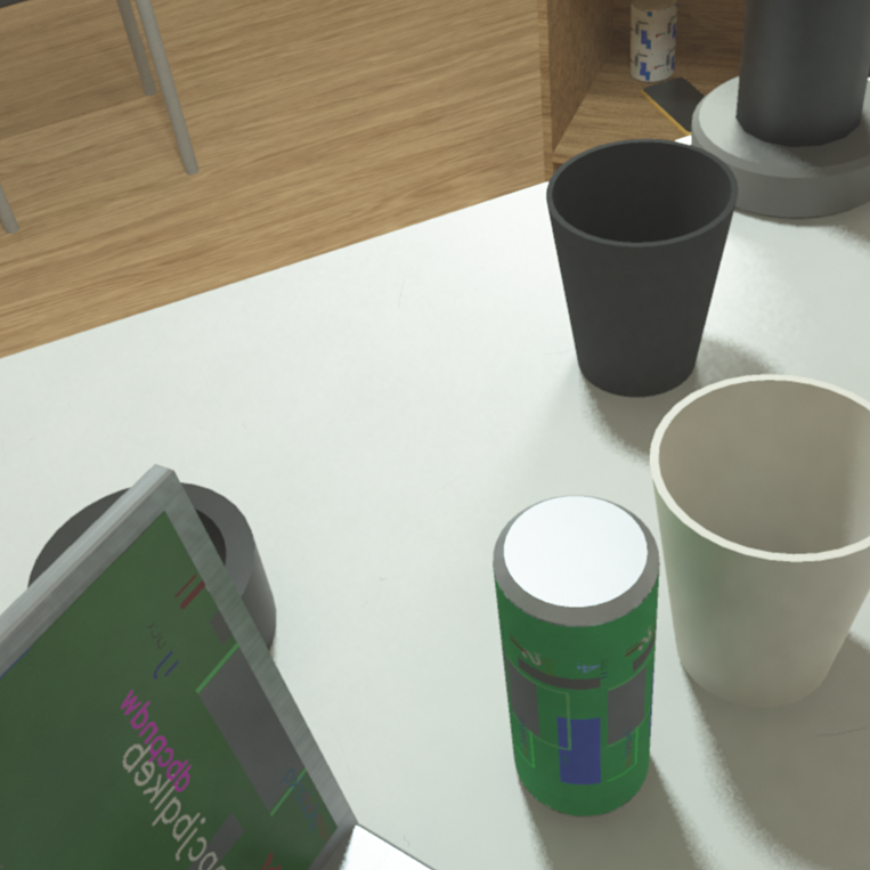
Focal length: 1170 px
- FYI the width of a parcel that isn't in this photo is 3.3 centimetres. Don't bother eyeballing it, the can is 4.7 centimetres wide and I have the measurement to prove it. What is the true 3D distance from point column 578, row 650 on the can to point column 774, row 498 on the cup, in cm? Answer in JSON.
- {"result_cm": 14.6}
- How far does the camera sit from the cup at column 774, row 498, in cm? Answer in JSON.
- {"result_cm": 45.1}
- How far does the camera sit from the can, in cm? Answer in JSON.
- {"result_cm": 34.6}
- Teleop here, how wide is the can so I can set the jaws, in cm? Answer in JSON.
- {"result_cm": 4.7}
